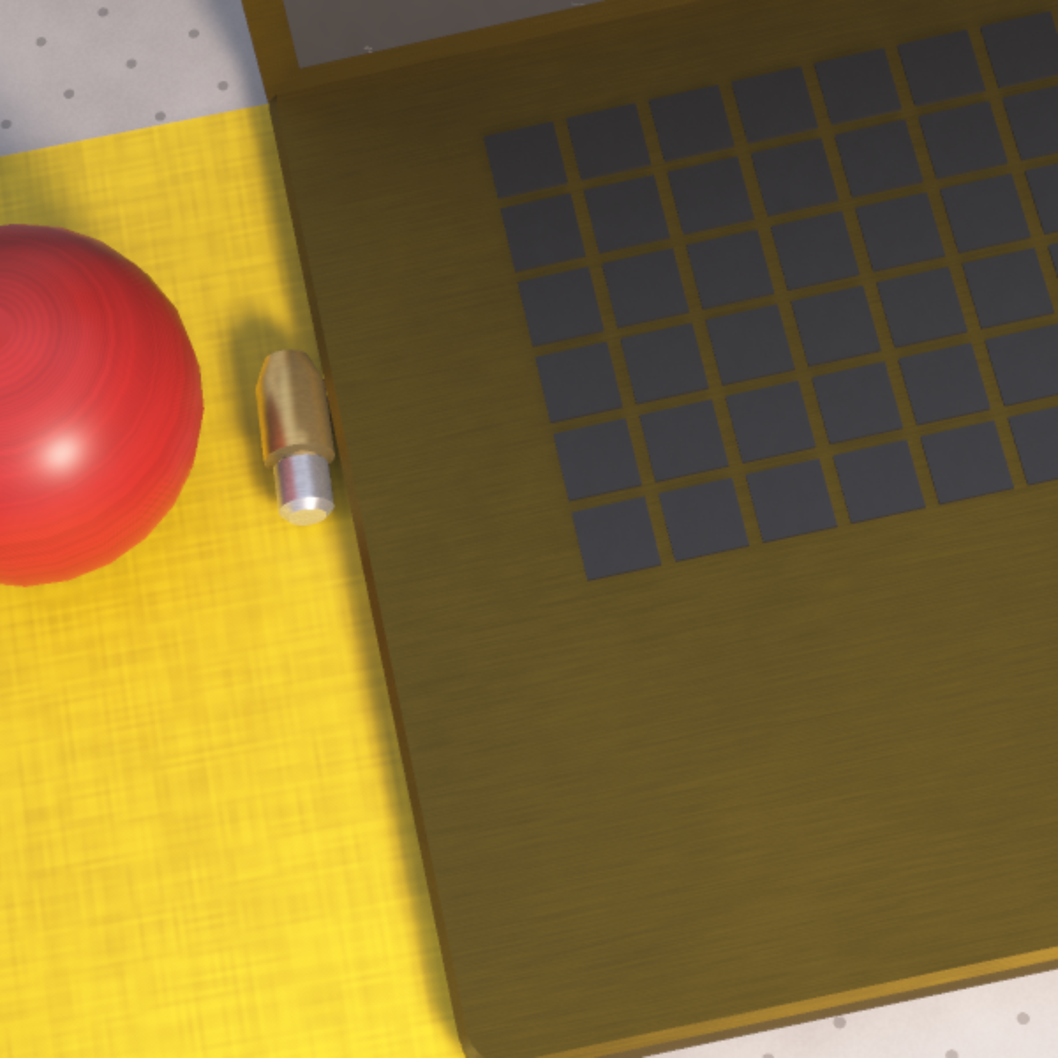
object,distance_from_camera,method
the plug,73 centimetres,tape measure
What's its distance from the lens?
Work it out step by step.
Distance: about 73.0 cm (as stated)
There's nothing to calculate: the depth is 73.0 cm.
